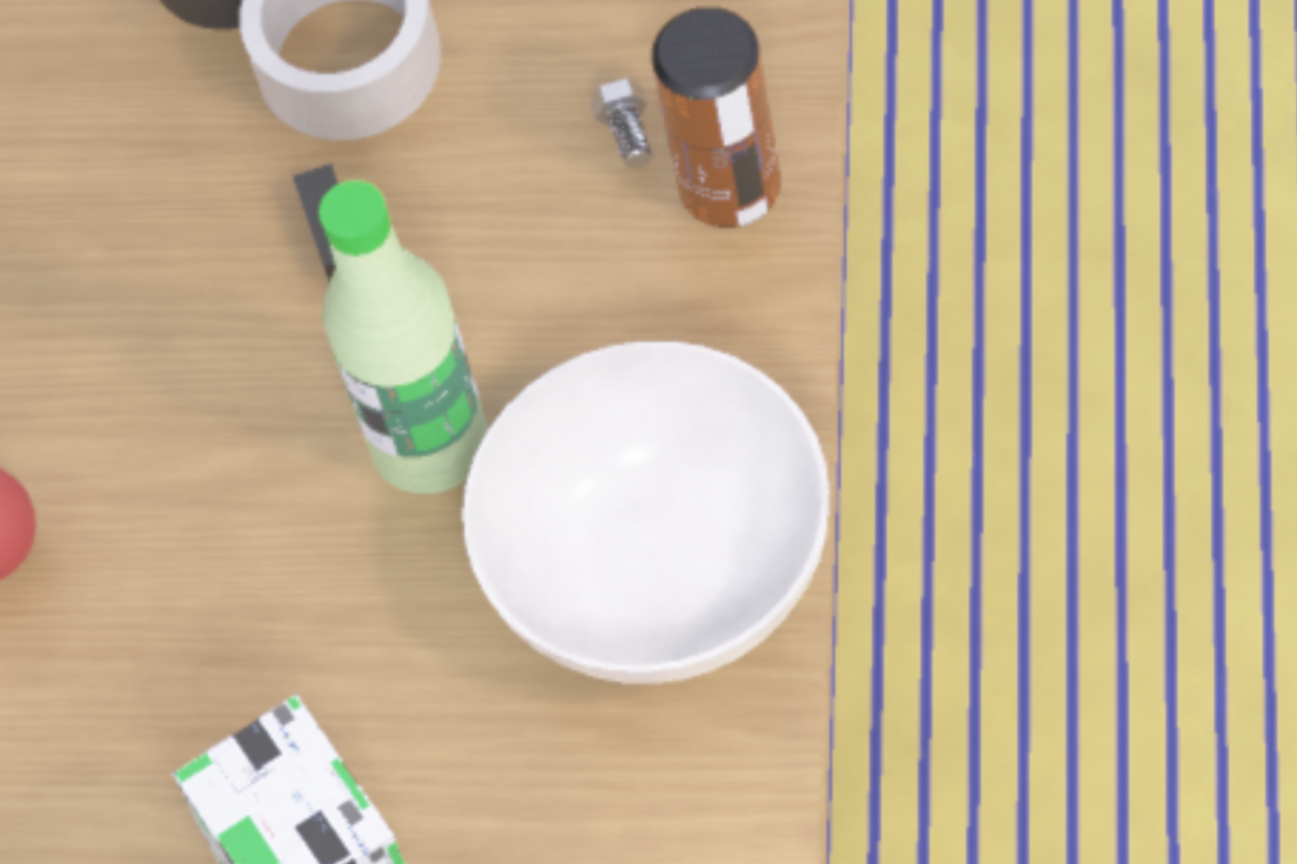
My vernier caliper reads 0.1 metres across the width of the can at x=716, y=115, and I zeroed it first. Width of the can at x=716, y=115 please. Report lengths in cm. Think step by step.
Actual span = 10.0 cm (as stated)
Answer: 10.0 cm
